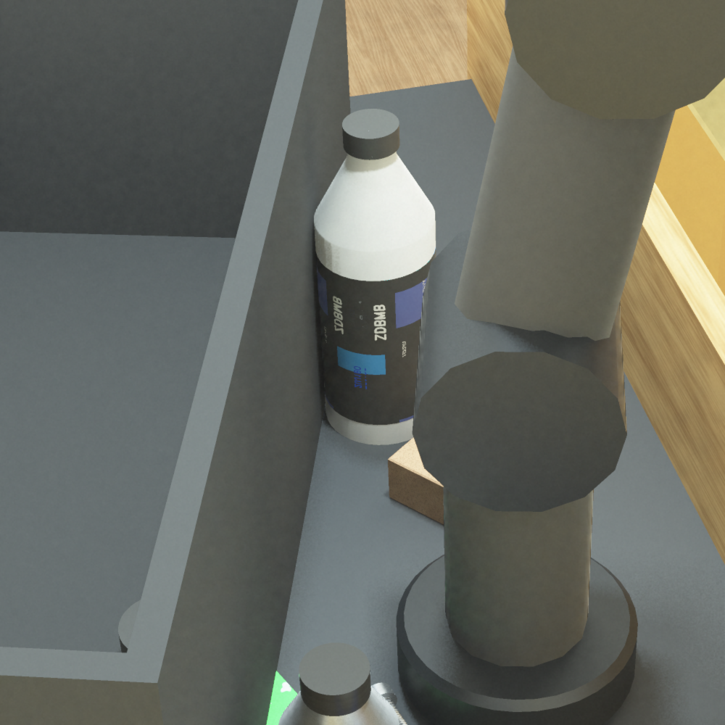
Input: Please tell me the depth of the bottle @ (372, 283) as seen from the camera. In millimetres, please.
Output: Around 1081 mm.
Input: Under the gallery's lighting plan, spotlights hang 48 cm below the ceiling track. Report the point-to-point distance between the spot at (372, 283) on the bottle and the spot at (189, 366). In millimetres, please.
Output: Around 175 mm.
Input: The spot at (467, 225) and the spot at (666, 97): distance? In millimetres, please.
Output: Around 574 mm.
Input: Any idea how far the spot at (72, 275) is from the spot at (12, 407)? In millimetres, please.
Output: Around 134 mm.
